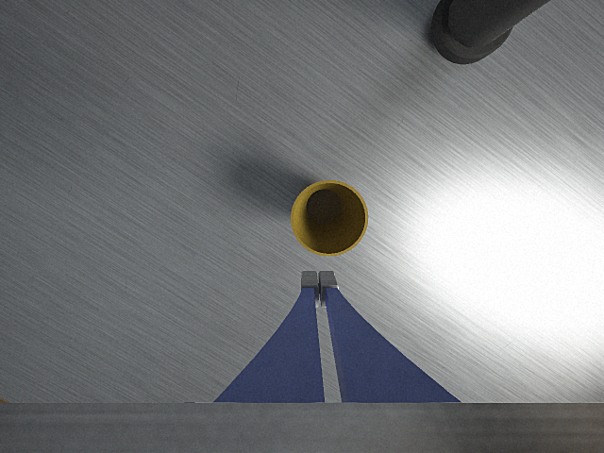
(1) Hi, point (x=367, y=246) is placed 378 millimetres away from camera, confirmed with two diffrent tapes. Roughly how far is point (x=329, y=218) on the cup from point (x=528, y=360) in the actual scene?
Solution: 389 millimetres.
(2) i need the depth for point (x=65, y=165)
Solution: 368 millimetres.
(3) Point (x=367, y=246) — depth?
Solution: 378 millimetres.
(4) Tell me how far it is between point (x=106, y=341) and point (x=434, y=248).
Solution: 540 millimetres.
